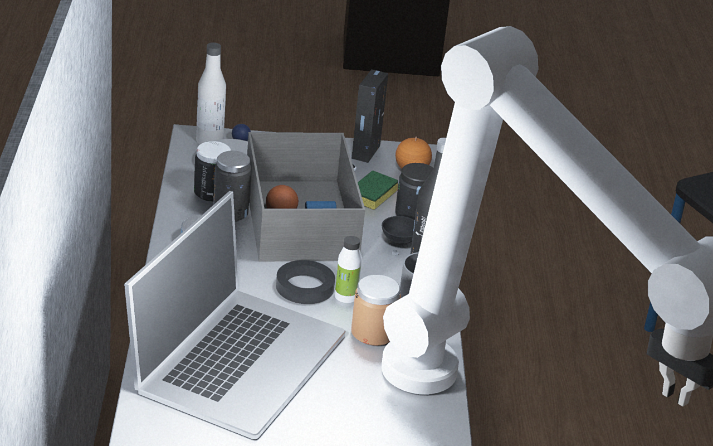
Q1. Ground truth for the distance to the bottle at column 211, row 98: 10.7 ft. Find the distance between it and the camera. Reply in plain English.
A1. I'll go with the given 10.7 ft.

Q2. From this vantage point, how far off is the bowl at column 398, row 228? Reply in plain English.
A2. Depth: 10.2 ft.

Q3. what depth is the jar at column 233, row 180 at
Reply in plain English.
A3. 9.9 ft from the camera.

